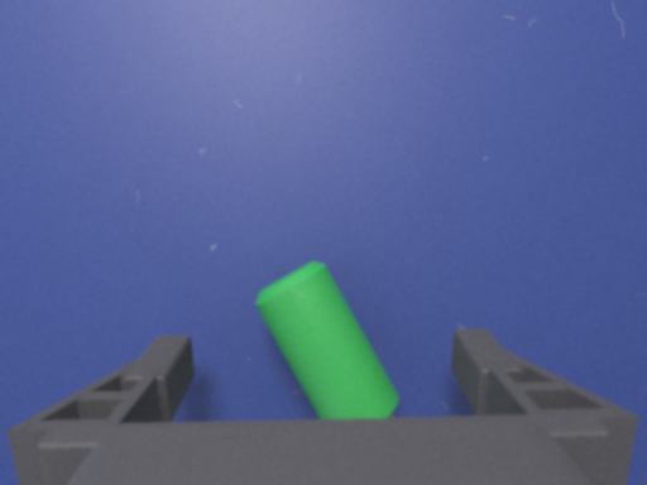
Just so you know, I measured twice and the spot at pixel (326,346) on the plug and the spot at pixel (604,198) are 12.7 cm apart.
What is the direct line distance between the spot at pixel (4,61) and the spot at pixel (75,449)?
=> 15.2 cm.
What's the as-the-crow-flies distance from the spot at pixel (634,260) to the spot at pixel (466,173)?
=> 7.5 cm.
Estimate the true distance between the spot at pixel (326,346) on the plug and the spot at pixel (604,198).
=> 12.7 cm.
